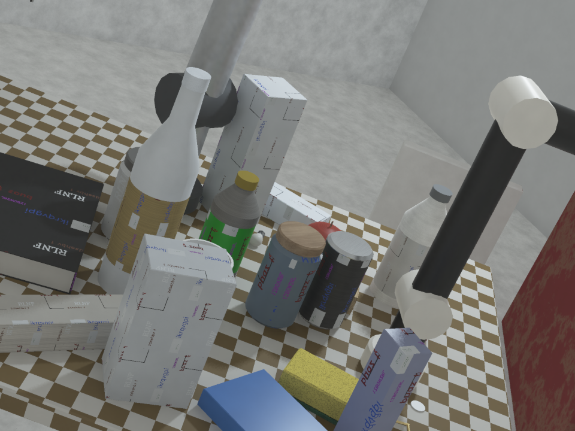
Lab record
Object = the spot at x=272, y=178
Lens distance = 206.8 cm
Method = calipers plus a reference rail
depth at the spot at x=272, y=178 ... 206.8 cm.
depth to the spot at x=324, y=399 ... 161.3 cm.
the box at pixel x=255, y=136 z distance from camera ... 197.3 cm.
